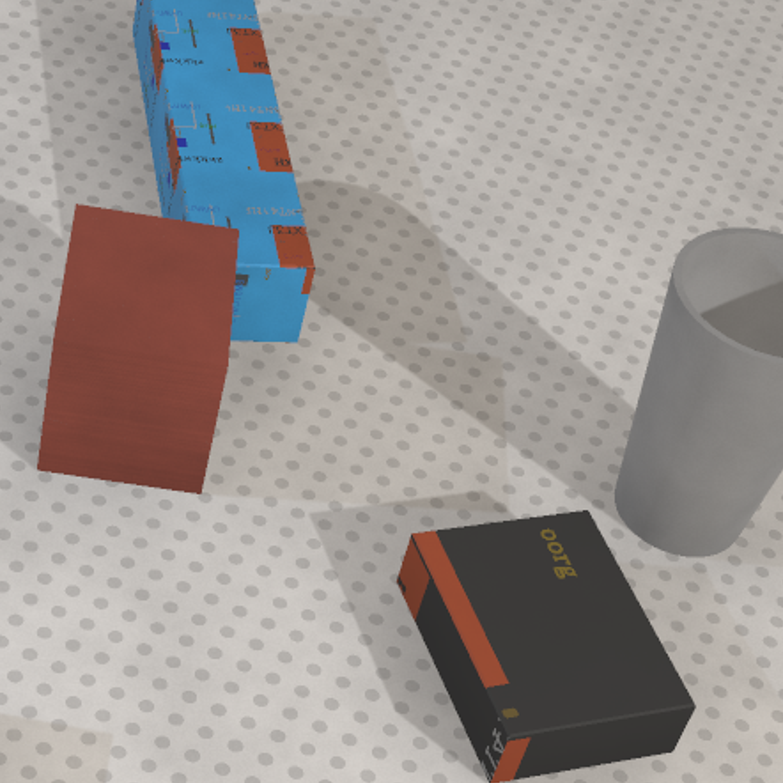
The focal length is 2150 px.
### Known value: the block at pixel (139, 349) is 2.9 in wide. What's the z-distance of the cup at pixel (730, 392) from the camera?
35.4 in

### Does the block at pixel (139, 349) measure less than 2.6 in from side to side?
nope

